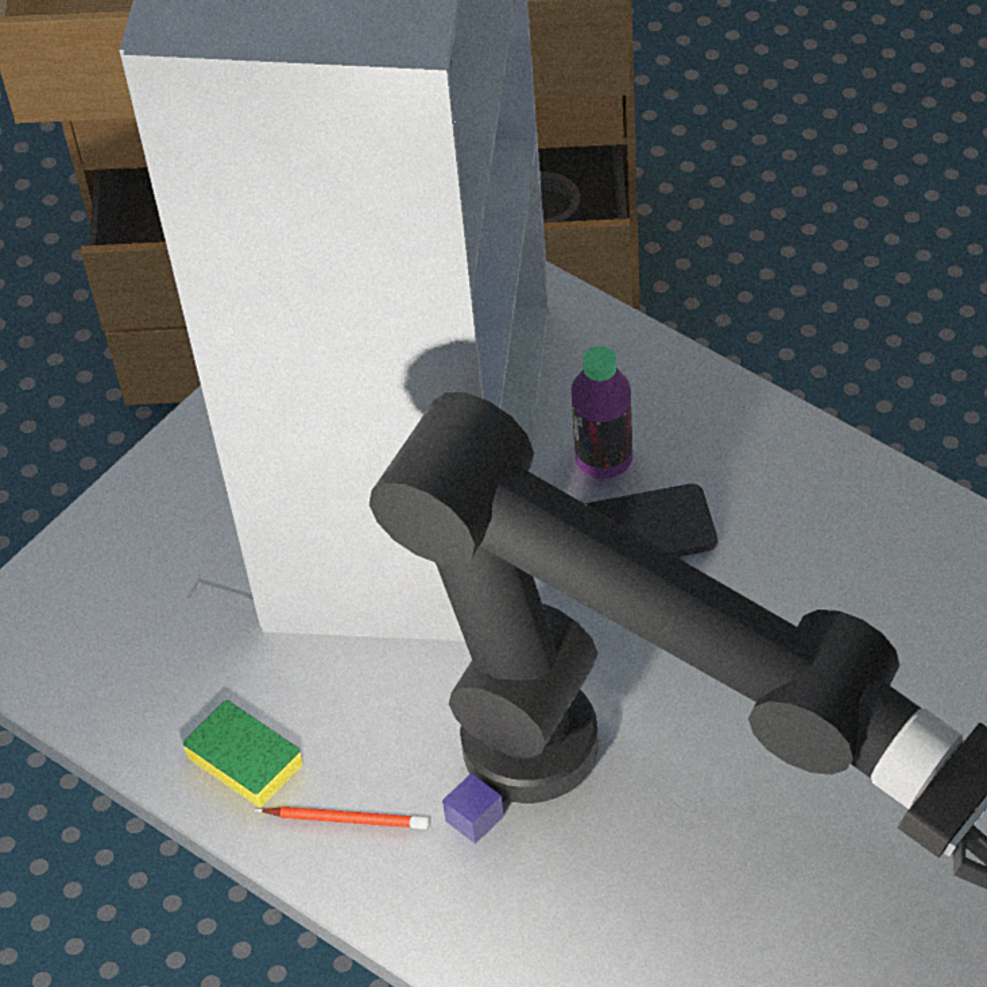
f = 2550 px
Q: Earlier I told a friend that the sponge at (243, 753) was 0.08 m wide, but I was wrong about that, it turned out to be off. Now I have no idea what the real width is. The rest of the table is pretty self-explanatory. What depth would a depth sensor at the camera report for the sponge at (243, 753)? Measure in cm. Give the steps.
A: Physical span ≈ 6.0 cm
Edges: (222, 782), (262, 724)
Span in pixels = √((262 − 222)² + (782 − 724)²) = 70 px
Depth = focal length × physical span ÷ span in pixels = 2550 × 6.0 ÷ 70 = 218.6 cm
